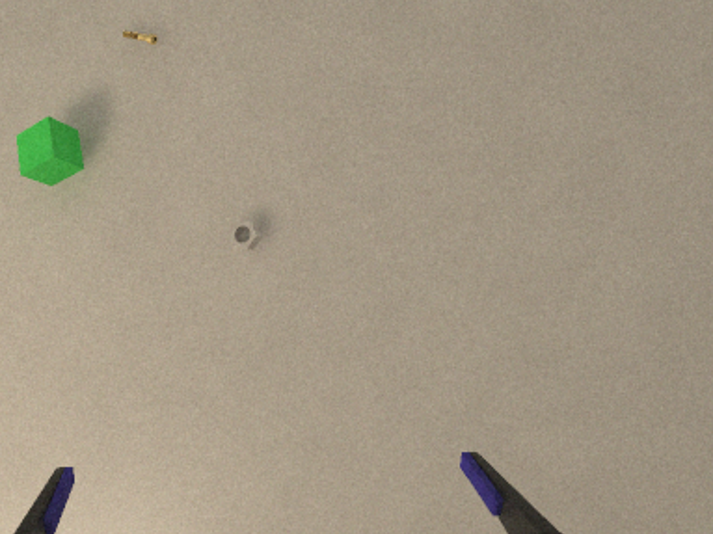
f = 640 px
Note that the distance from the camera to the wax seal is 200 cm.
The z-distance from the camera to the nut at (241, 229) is 46.3 cm.
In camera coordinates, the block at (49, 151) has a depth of 48.5 cm.
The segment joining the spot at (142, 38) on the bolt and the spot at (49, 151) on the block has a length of 13.1 cm.
